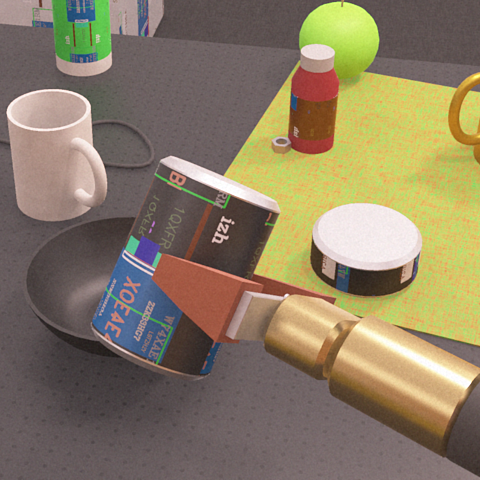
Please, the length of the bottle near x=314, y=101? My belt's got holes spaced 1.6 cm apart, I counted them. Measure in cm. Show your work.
Depth ~ 94.8 cm
Edges: (309, 153), (318, 44)
Apparent size = sqrt((318 - 309)**2 + (153 - 44)**2) = 109 px
Focal length ~ 1040 px
Real size = depth * apparent size / focal length = 94.8 * 109 / 1040 = 9.9 cm
